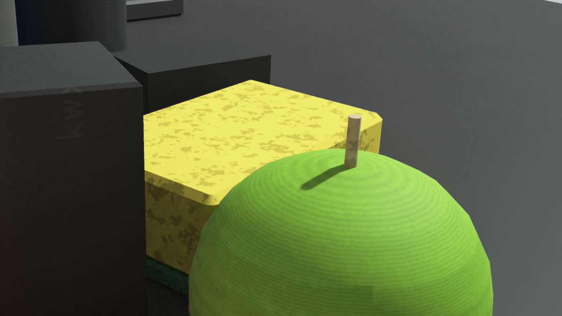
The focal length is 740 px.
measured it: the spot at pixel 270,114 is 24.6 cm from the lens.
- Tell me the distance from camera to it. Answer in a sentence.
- The camera is separated from the spot at pixel 270,114 by 24.6 cm.
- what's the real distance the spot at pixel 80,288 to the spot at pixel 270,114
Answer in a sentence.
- The 3D distance between the spot at pixel 80,288 and the spot at pixel 270,114 comes to 11.2 cm.
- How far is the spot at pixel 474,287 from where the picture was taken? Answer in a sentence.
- The spot at pixel 474,287 sits 13.5 cm from the camera.
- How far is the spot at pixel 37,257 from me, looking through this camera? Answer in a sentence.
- Seen from the camera, the spot at pixel 37,257 lies at a depth of 14.2 cm.
